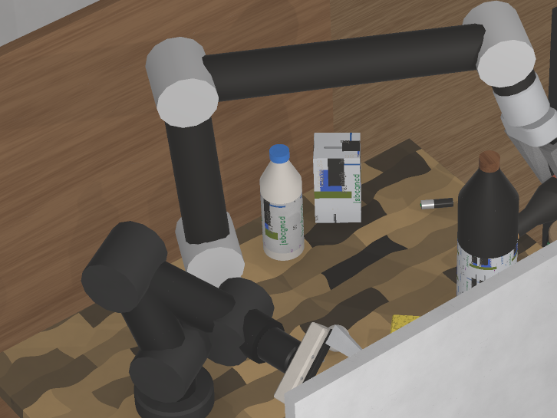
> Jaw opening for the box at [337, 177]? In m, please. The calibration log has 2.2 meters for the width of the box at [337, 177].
I think there's been a mix-up: it looks like 0.07 meters, not 2.2 meters.
